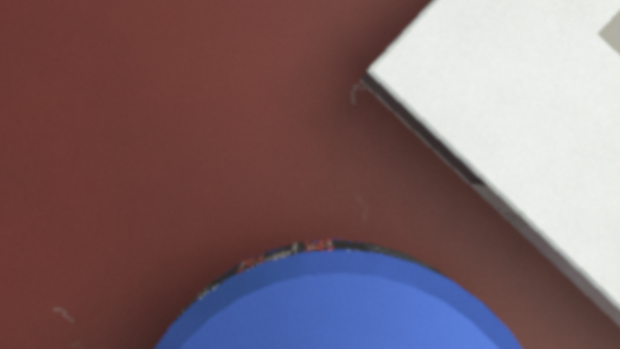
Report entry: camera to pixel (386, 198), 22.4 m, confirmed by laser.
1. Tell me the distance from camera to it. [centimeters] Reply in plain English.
Roughly 22.4 centimetres. The 22.4 m figure must have the wrong number or unit.
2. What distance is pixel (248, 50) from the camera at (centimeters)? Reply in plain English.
It's 22.4 centimetres away.
